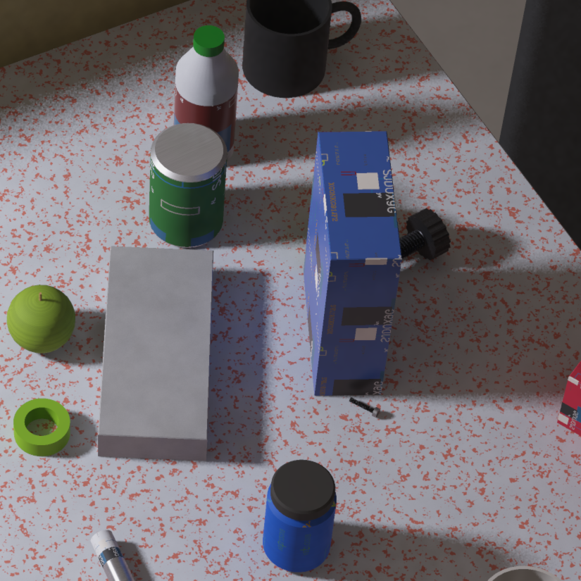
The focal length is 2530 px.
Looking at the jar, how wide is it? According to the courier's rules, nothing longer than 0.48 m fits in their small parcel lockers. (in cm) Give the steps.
Distance ≈ 221.9 cm
Endpoints: (266, 512), (334, 519)
Span in the image = √((334 − 266)² + (519 − 512)²) = 68 px
Real span = distance × span in the image / focal length = 221.9 × 68 / 2530 = 6.0 cm
